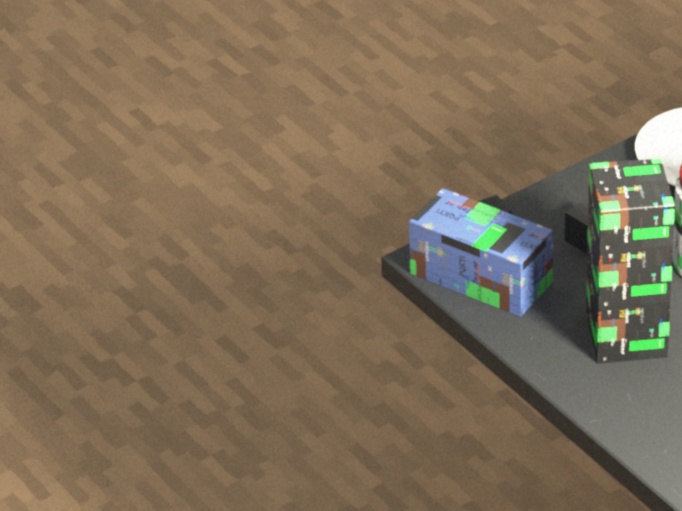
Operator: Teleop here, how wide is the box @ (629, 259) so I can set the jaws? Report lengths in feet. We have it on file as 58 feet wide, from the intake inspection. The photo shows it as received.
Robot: I think there's been a mix-up: it looks like 0.3 feet, not 58 feet.
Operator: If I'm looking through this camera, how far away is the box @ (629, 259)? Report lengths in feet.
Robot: 9.3 feet
